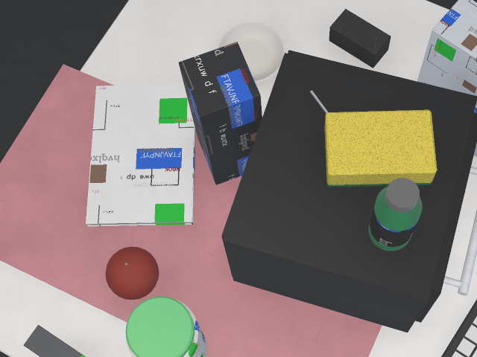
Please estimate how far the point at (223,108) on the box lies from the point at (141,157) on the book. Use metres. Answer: 0.23 m
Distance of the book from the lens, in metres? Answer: 1.07 m
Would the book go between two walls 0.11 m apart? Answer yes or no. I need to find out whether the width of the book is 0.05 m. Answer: no
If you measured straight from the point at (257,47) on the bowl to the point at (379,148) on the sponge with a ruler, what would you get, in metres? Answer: 0.35 m
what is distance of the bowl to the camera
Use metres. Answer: 1.14 m
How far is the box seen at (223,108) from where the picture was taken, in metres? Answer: 0.88 m
